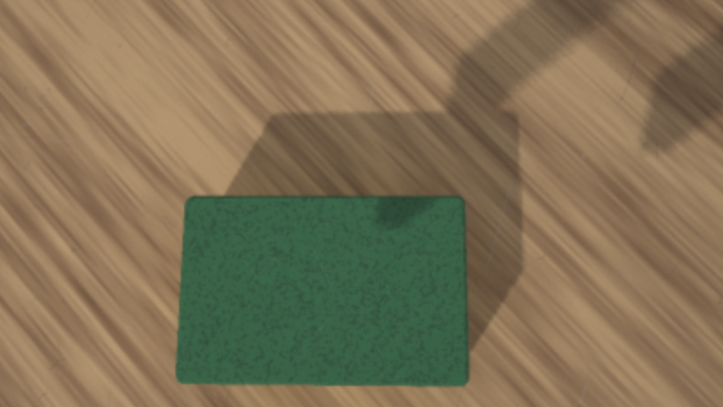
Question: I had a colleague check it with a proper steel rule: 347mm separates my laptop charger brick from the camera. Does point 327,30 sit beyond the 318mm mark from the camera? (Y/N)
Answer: N.

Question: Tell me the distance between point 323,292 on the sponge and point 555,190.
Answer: 93mm.

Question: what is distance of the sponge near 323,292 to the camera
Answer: 209mm.

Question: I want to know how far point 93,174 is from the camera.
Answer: 252mm.

